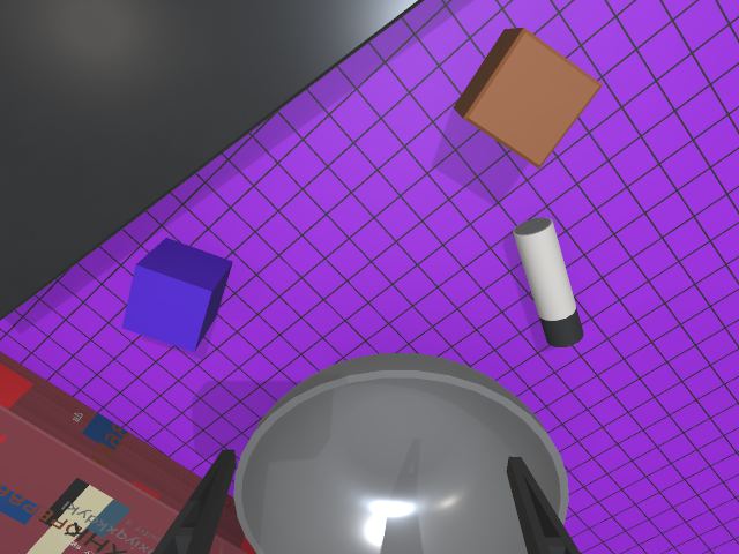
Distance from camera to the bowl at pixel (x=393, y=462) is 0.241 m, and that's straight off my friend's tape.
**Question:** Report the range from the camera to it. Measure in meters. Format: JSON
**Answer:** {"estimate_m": 0.241}

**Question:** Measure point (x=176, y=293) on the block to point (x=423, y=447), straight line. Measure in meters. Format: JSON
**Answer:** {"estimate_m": 0.129}

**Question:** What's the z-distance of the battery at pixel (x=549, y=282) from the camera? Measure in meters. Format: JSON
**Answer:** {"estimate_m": 0.19}

